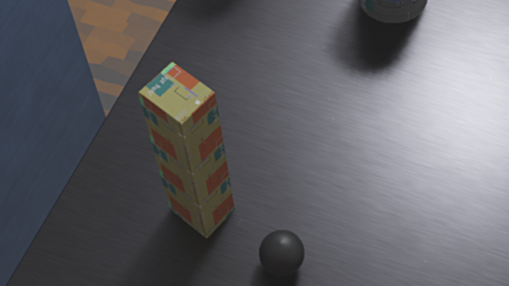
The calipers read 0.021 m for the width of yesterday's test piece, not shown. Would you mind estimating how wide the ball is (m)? 0.038
